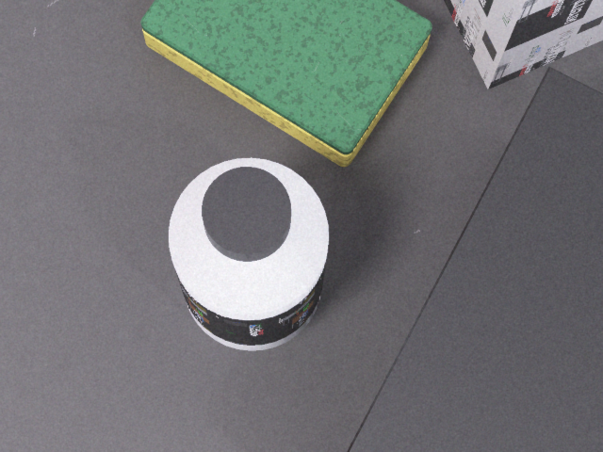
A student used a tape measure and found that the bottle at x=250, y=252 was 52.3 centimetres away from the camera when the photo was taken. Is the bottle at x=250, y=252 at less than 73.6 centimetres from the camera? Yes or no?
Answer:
yes
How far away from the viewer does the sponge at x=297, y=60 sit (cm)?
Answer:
about 64.5 centimetres
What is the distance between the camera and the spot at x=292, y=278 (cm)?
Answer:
about 55.2 centimetres
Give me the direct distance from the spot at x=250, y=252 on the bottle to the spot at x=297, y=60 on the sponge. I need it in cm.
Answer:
about 14.5 centimetres
